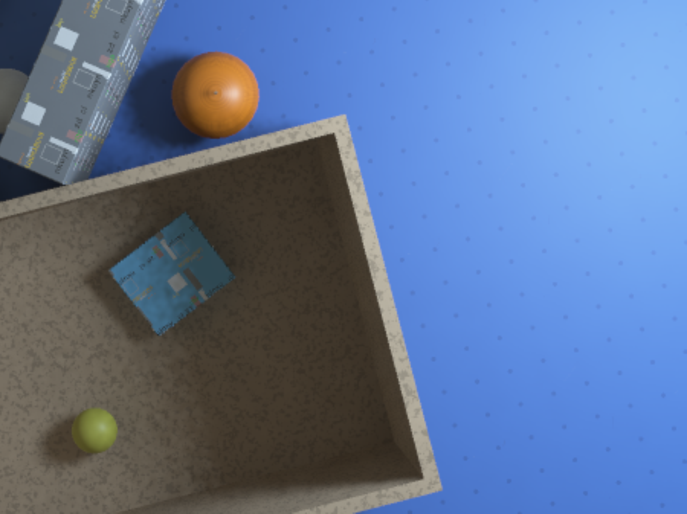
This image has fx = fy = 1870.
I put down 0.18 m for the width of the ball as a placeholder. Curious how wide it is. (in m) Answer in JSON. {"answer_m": 0.04}
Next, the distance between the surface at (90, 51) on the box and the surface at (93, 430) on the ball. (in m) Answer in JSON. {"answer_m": 0.39}
